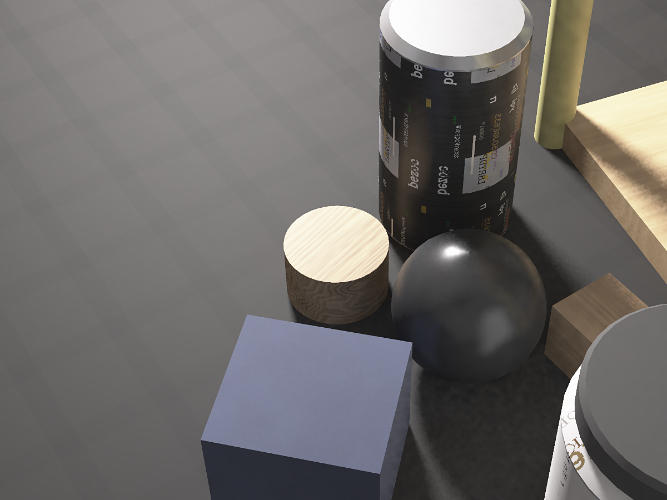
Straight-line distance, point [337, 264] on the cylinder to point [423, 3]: 12 centimetres.
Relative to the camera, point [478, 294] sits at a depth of 49 centimetres.
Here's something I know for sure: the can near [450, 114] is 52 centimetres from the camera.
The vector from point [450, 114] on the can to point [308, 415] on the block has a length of 15 centimetres.
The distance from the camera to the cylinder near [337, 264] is 55 centimetres.
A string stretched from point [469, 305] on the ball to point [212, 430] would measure 12 centimetres.
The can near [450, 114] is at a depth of 52 centimetres.
